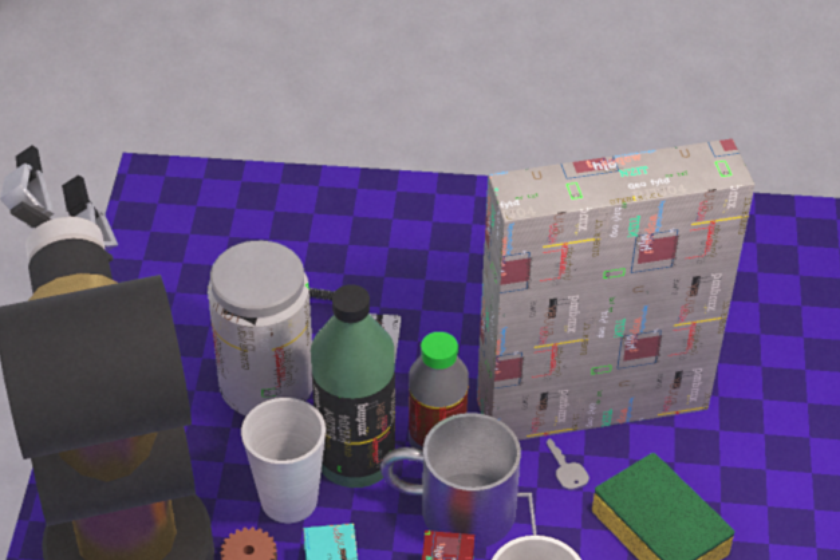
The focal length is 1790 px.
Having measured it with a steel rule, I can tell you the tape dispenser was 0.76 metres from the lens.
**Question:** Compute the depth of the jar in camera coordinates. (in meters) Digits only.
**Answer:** 1.51

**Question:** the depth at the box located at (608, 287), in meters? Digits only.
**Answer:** 1.45

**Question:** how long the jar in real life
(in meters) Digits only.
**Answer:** 0.14

